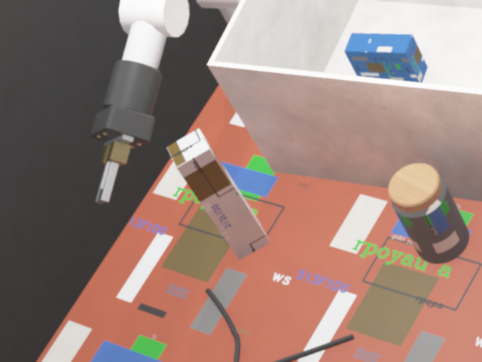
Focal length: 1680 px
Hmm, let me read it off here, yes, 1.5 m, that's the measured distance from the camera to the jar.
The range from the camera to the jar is 1.5 m.
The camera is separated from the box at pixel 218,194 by 1.6 m.
